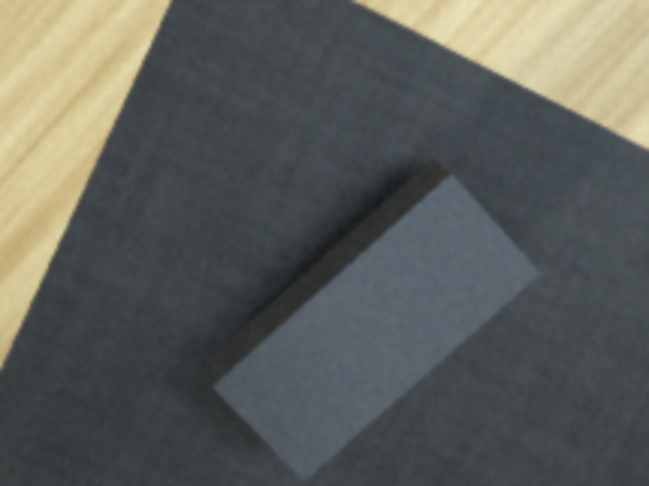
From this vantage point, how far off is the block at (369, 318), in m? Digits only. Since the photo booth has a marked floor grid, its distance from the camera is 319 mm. 0.319
